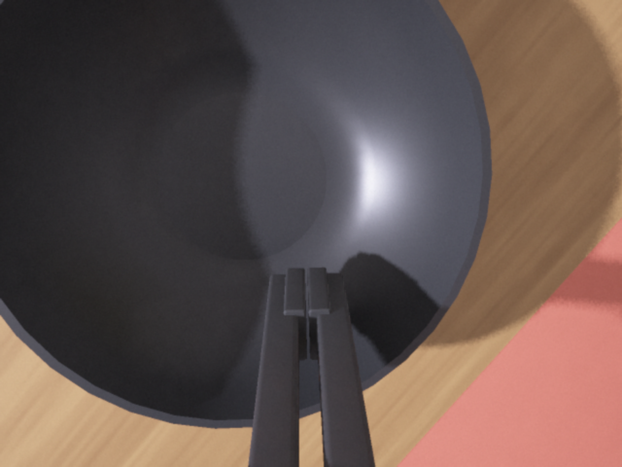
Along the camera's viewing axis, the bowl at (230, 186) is 16.1 cm out.
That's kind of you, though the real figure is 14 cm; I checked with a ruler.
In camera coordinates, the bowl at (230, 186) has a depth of 14 cm.
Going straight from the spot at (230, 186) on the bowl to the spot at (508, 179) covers 10.1 cm.
